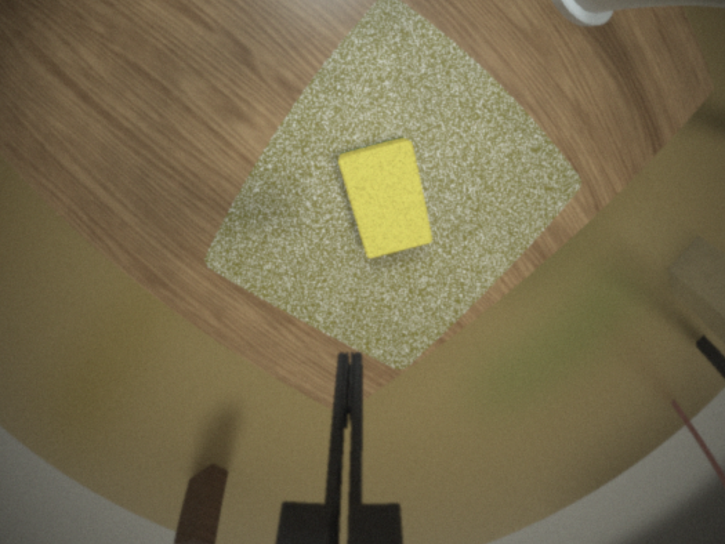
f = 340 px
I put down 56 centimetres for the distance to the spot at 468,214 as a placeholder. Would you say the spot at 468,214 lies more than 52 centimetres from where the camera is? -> no
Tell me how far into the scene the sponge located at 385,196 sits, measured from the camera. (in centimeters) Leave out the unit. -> 33
